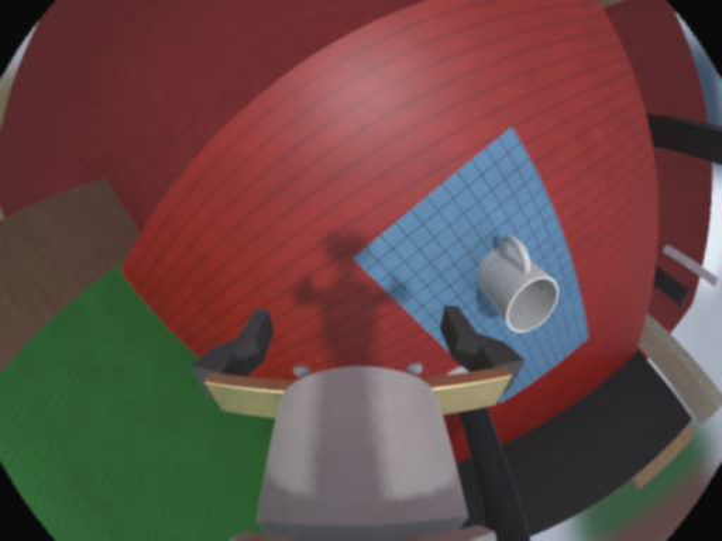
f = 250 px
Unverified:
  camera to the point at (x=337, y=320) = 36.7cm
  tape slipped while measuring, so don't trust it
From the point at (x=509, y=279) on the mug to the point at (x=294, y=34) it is 129.1cm.
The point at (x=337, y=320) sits 37.7cm from the camera.
